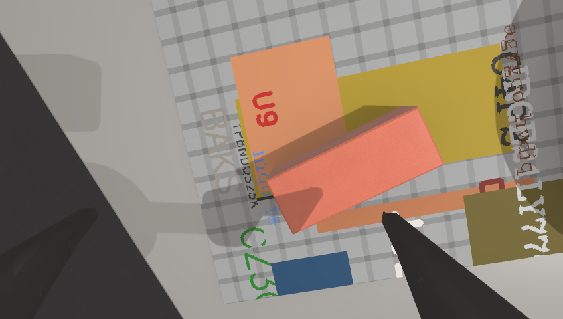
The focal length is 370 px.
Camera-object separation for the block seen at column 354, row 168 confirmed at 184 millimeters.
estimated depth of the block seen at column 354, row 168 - 184 millimeters
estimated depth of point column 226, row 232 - 231 millimeters
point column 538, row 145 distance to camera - 209 millimeters
